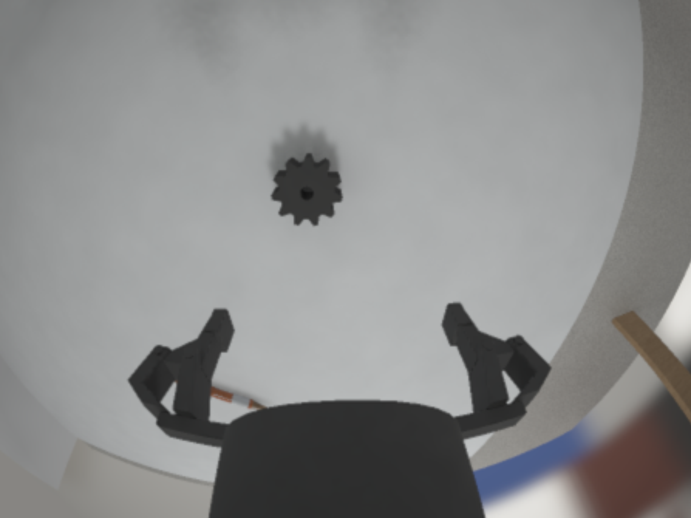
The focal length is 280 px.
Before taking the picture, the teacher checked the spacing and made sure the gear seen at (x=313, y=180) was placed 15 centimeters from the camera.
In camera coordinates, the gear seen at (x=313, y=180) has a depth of 15 centimeters.
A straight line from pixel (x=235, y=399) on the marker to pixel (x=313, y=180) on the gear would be 25 centimeters long.
